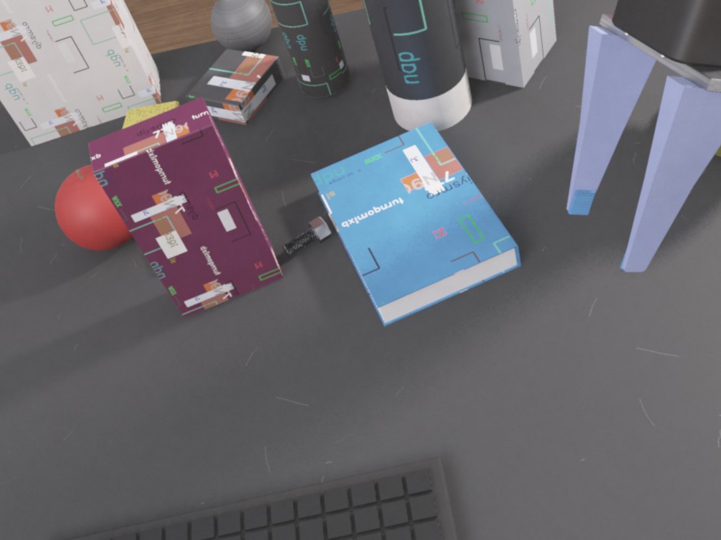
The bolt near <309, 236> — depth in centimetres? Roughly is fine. ~78 centimeters
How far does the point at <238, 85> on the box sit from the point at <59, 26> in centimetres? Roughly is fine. ~18 centimeters
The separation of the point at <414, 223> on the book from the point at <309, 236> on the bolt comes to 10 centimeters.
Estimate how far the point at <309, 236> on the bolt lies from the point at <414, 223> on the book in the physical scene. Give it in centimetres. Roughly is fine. 10 centimeters
